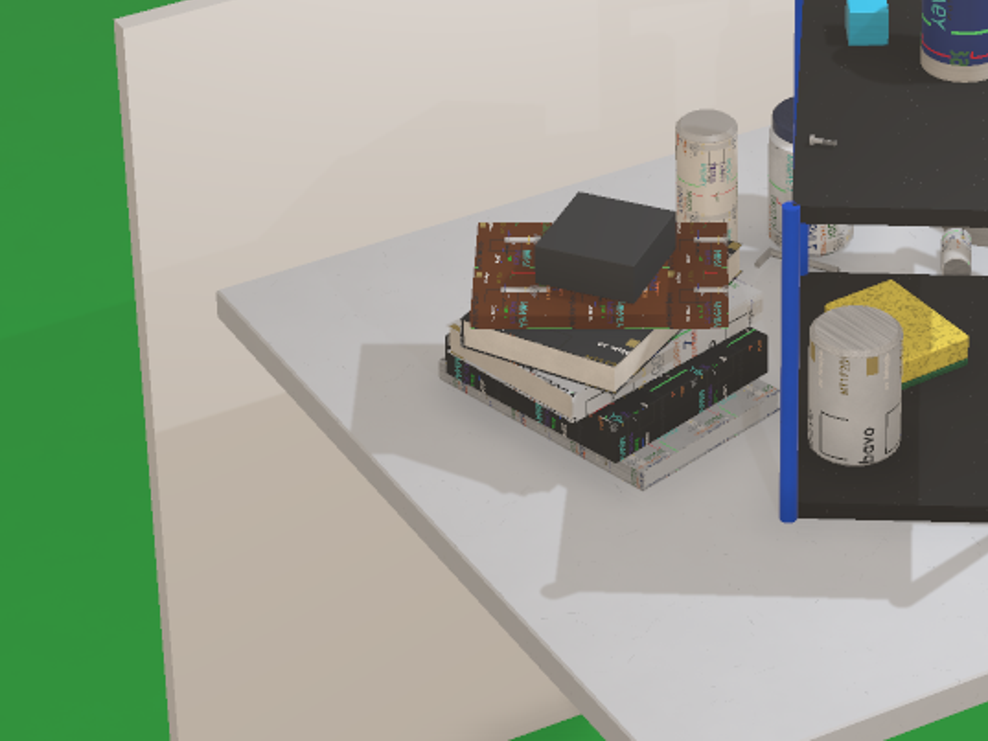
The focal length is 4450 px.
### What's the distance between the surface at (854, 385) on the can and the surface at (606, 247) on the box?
0.23 metres.

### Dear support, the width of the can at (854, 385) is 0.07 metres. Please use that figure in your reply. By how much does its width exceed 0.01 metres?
0.06 metres.

